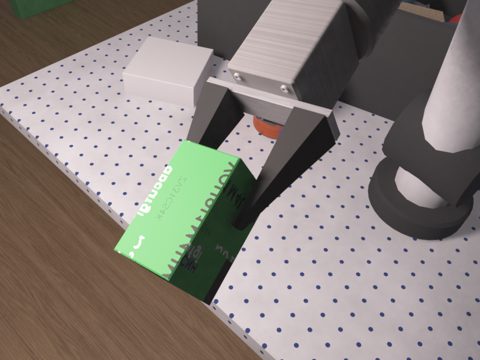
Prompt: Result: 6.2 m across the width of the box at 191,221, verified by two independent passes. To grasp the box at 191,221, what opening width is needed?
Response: About 6.2cm, going by the photo. Is 6.2 m a typo?

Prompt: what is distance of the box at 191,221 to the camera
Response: 23.7cm

